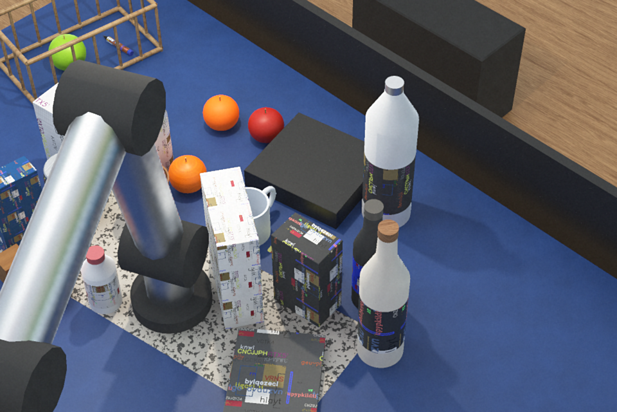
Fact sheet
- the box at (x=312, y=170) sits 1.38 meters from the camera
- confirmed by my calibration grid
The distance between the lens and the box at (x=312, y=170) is 1.38 meters.
